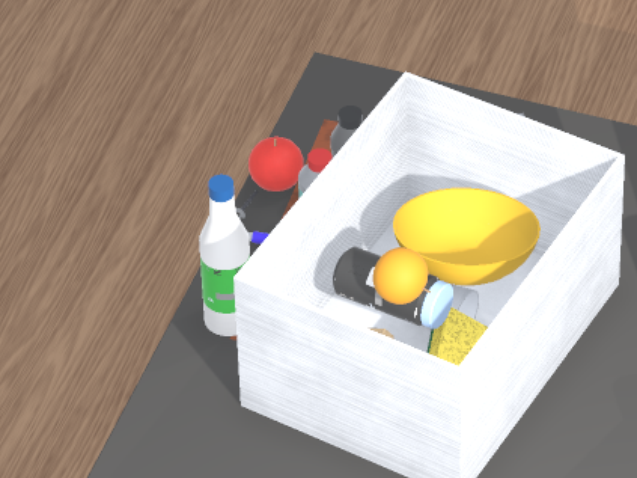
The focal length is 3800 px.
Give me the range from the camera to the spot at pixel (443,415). 14.3 feet
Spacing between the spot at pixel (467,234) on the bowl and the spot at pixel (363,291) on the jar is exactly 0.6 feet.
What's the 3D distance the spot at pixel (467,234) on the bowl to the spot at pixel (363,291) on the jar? 0.6 feet
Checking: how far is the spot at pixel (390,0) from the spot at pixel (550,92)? 1.1 feet
